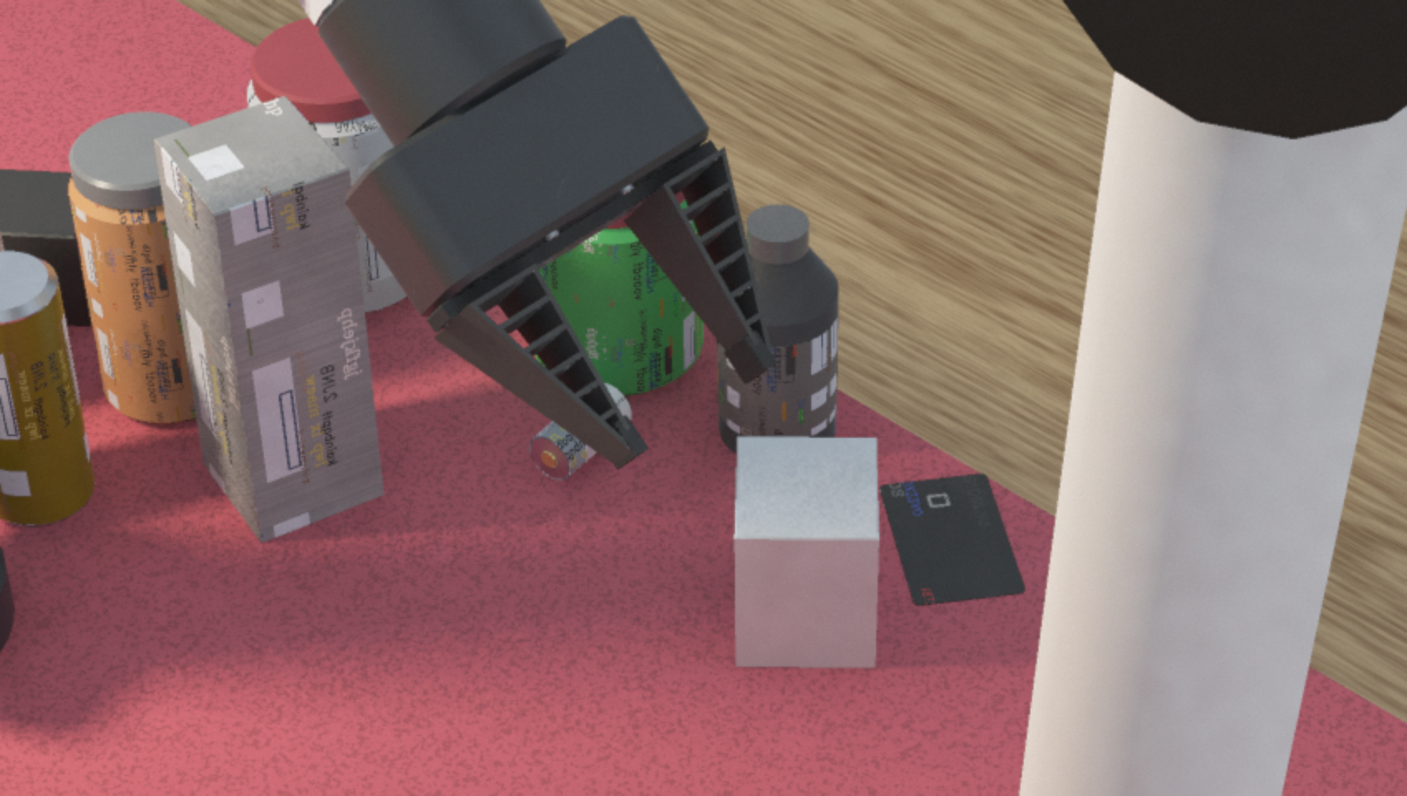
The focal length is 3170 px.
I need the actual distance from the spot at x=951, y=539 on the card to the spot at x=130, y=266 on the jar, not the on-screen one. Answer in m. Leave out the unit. 0.42
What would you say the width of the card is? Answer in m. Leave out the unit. 0.05
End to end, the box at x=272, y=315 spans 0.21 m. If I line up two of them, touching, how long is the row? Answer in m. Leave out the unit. 0.42
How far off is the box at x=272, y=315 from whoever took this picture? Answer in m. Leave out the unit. 1.46
